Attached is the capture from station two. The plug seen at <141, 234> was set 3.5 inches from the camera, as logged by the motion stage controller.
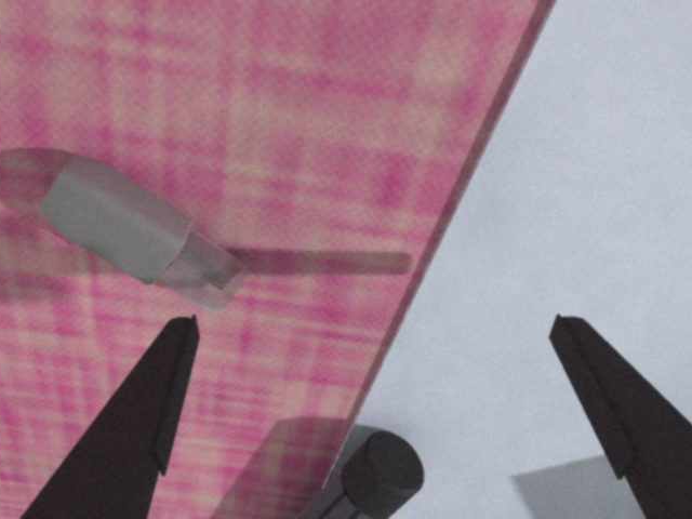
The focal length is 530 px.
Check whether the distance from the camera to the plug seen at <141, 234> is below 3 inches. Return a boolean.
false
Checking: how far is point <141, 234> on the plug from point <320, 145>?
1.4 inches
